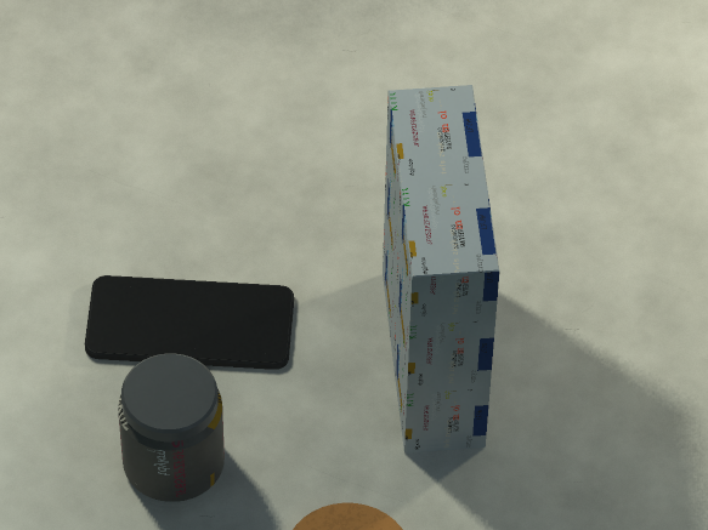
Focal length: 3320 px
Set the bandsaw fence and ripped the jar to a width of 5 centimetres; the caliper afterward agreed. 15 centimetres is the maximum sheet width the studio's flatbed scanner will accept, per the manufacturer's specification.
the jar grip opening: 5 centimetres
